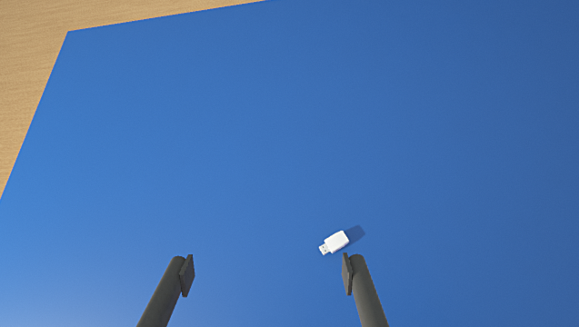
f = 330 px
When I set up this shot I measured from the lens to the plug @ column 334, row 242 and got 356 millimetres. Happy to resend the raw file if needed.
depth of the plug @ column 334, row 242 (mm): 356
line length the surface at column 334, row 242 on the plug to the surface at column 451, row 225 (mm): 122
